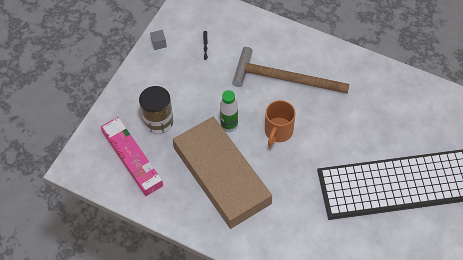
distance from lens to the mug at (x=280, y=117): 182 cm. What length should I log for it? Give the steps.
Depth = 182.0 cm (given)
Edges: (278, 142), (281, 100)
Apparent size = sqrt((281 - 278)**2 + (142 - 100)**2) = 42 px
Focal length ~ 760 px
Actual size = depth * apparent size / focal length = 182.0 * 42 / 760 = 10.1 cm
